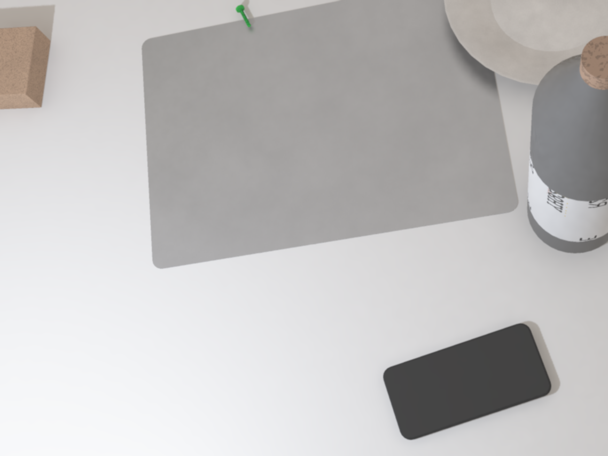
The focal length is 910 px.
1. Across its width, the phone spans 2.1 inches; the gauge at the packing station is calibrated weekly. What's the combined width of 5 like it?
10.5 inches
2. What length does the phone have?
4.4 inches
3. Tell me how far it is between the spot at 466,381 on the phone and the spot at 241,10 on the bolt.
14.2 inches
